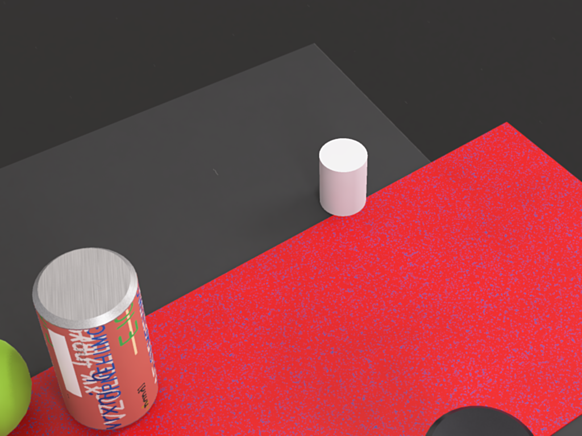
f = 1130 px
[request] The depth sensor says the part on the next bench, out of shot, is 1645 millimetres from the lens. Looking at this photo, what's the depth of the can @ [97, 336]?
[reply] approx. 696 millimetres
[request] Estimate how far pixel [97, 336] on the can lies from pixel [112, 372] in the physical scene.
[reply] approx. 41 millimetres
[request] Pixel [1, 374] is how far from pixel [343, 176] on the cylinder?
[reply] approx. 297 millimetres
